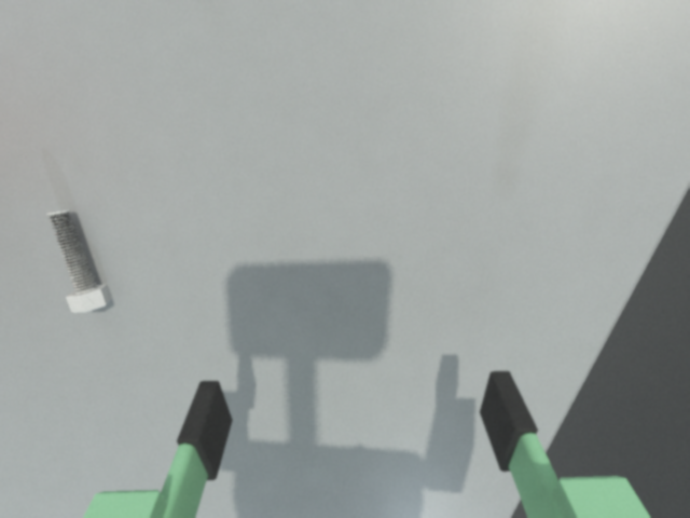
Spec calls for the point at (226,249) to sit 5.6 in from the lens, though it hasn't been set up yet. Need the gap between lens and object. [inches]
6.5 in
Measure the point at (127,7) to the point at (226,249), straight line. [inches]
4.1 in
